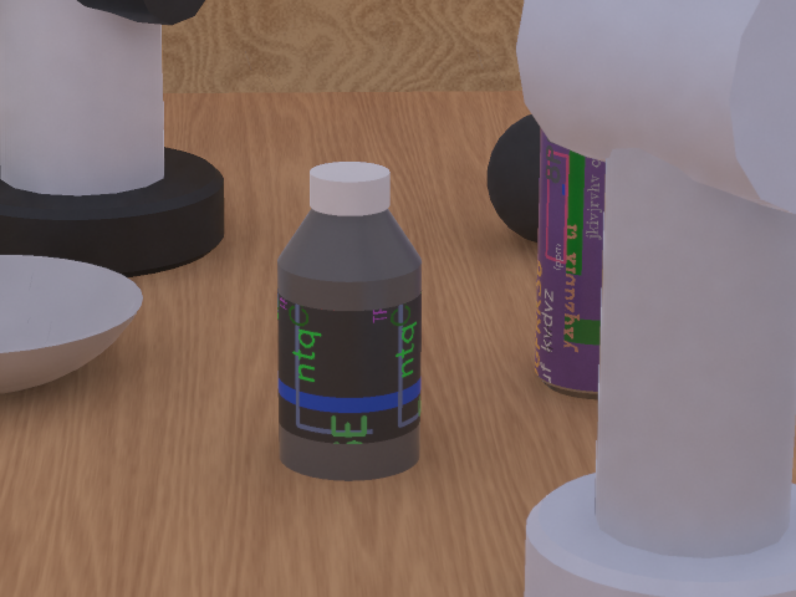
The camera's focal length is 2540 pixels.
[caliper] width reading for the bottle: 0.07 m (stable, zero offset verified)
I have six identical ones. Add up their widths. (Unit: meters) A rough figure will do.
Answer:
0.42 m
